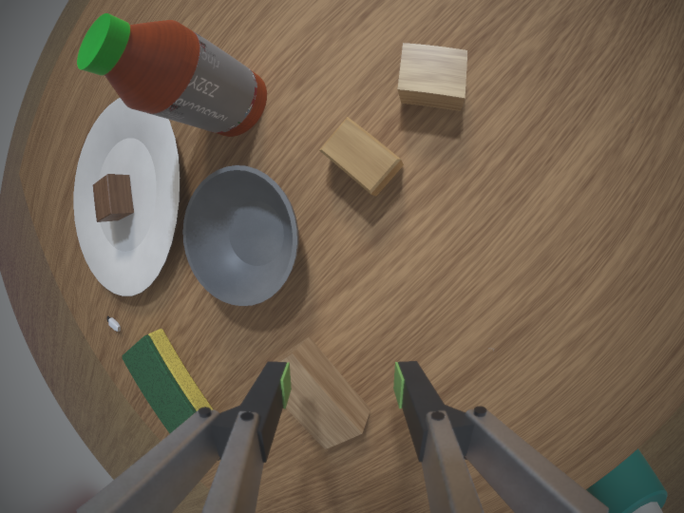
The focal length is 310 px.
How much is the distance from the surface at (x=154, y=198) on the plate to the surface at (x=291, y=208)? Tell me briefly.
About 15.7 centimeters apart.
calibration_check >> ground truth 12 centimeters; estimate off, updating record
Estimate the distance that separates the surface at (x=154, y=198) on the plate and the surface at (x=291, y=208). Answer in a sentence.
It comes to 12 centimeters.
